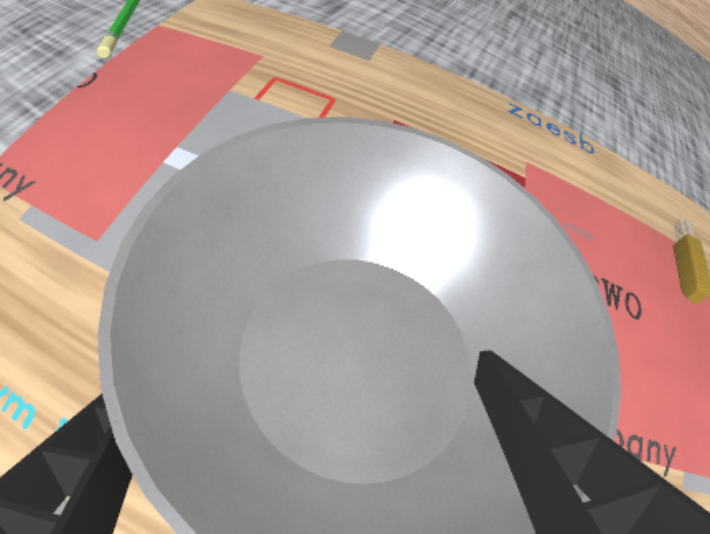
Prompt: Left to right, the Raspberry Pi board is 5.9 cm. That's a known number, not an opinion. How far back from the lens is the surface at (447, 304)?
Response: 15.4 cm

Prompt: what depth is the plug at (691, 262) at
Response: 19.6 cm

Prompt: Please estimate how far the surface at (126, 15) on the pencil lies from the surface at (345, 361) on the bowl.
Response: 22.9 cm

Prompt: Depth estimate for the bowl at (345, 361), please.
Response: 13.6 cm

